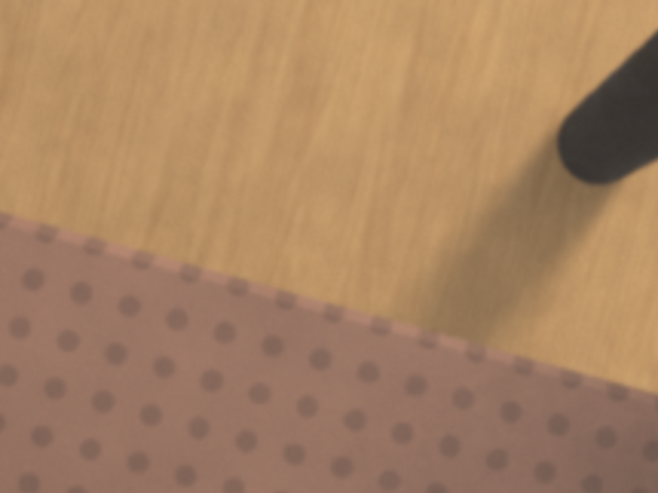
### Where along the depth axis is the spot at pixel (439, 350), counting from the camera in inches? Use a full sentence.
The camera depth at the spot at pixel (439, 350) is 7.5 inches.

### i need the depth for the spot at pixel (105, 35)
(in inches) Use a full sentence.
Measured from the camera, the spot at pixel (105, 35) is 44.9 inches away.

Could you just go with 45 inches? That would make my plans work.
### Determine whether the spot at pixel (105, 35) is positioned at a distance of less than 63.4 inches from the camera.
Yes.

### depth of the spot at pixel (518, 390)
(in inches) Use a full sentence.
The distance between the lens and the spot at pixel (518, 390) is 7.5 inches.

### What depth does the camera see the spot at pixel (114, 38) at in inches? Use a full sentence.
The camera depth at the spot at pixel (114, 38) is 44.9 inches.

